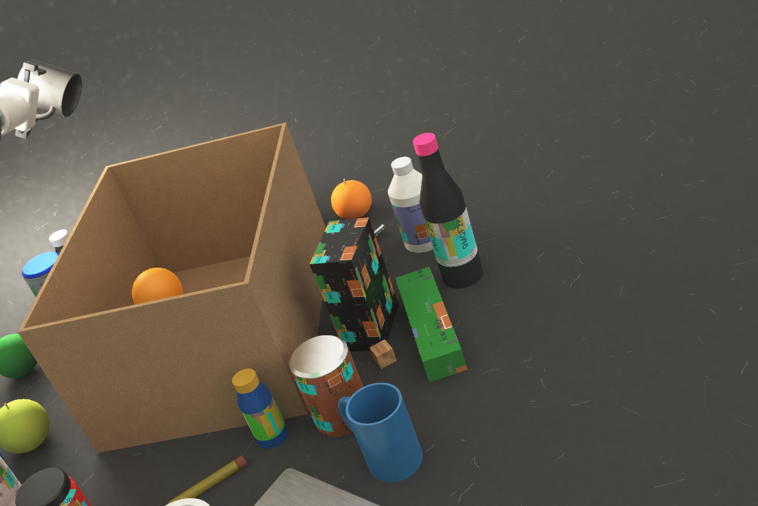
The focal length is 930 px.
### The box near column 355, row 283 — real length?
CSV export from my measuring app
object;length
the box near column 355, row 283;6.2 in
6.2 in

